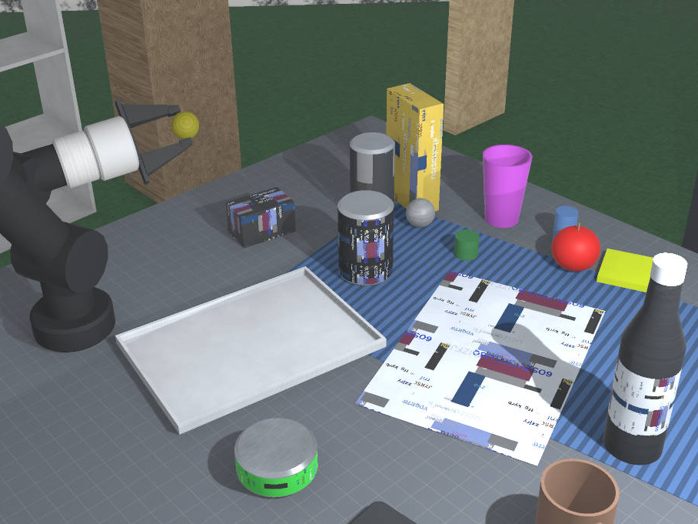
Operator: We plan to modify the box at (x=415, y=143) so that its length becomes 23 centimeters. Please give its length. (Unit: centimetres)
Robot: 16
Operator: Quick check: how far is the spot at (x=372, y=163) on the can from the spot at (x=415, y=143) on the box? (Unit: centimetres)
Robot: 7
